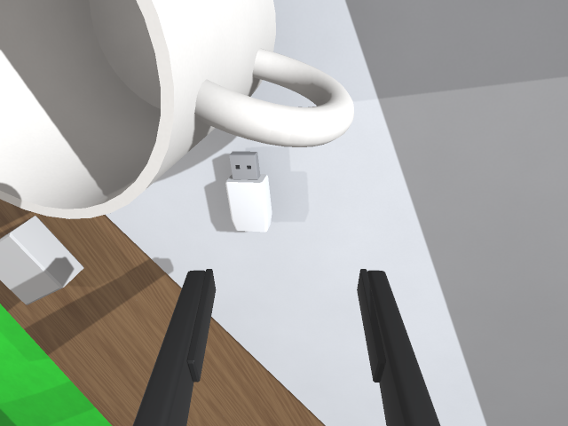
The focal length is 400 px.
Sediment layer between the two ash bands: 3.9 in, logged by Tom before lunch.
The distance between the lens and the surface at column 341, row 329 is 8.8 in.
